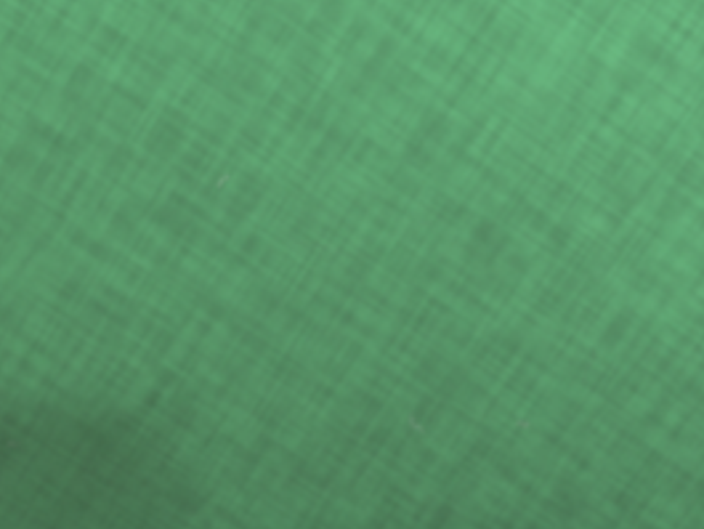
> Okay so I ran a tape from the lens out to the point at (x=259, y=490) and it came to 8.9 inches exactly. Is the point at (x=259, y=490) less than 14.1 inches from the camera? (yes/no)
yes
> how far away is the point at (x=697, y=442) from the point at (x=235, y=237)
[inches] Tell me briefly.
Straight line: 3.4 inches.
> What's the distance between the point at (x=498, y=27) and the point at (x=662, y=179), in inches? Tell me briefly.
It comes to 1.5 inches.
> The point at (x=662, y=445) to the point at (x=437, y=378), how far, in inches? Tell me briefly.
Straight line: 1.6 inches.
